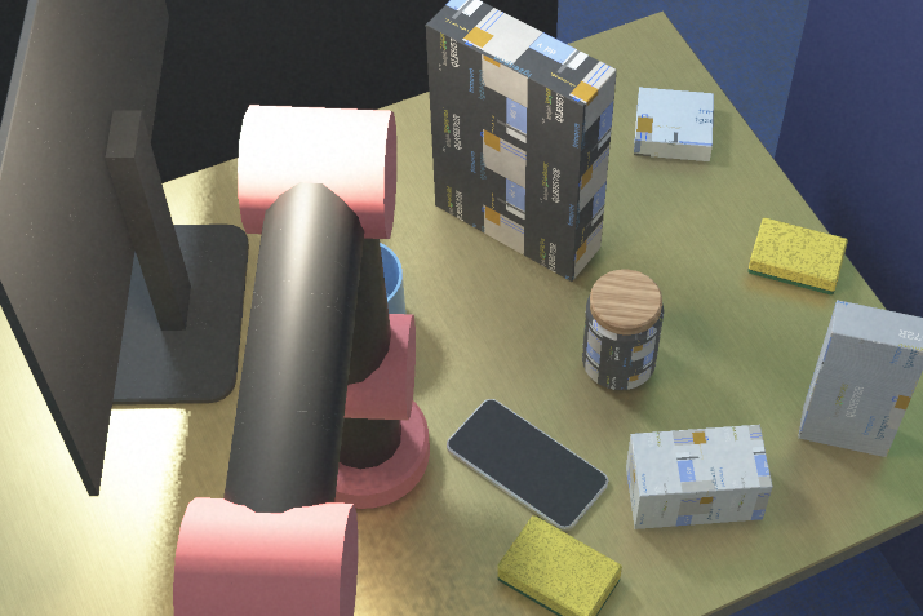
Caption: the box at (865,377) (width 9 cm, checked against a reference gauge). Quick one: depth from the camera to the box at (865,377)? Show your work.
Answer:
Real size = 9.0 cm (from the question)
Opposite edges: (818, 364), (911, 393)
Size in the image = sqrt((911 - 818)^2 + (393 - 364)^2) = 97 px
Focal length: about 1540 px
Distance = focal length * real size / size in the image = 1540 * 9.0 / 97 = 142.9 cm
